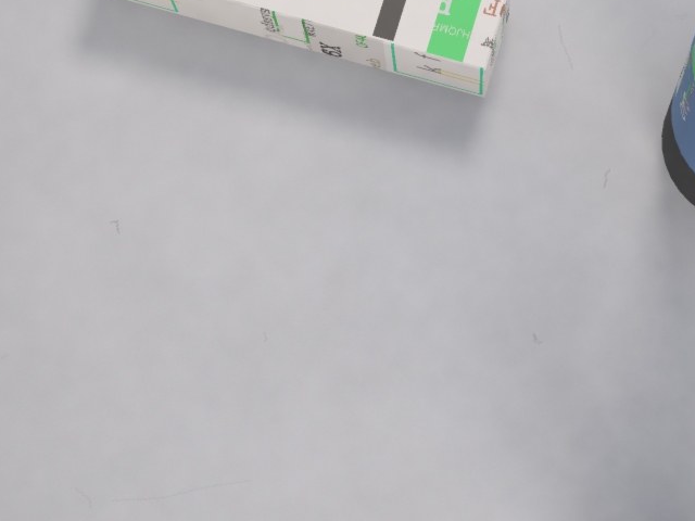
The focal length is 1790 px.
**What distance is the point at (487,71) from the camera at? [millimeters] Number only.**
762

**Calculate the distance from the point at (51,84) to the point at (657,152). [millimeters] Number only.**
270

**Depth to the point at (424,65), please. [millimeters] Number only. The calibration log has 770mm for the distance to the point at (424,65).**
770

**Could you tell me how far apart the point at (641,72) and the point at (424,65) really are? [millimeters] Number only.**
99

